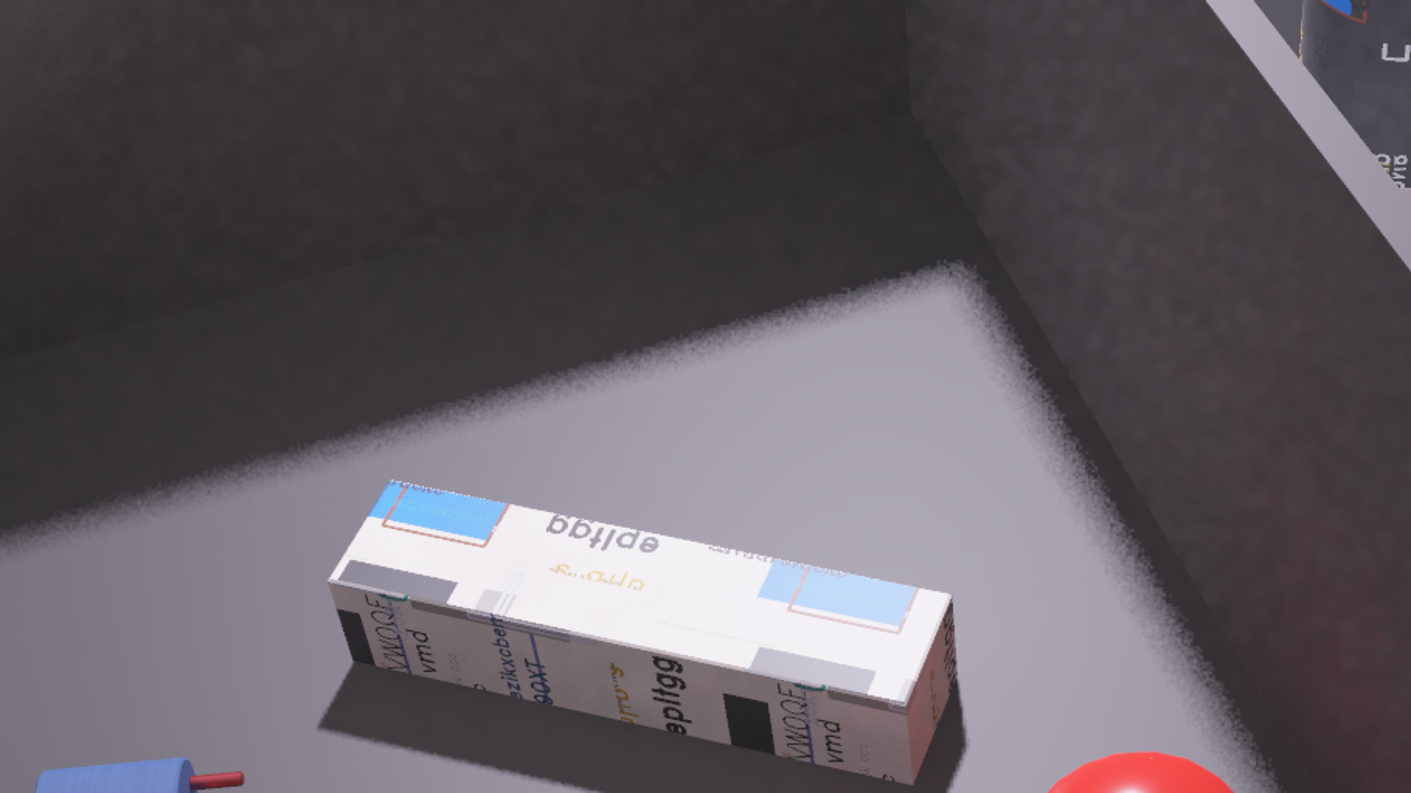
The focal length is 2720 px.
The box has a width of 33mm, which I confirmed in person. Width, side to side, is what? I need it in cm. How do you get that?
Physical span ~ 3.3 cm (given)
No estimate is needed, so the answer is 3.3 cm.
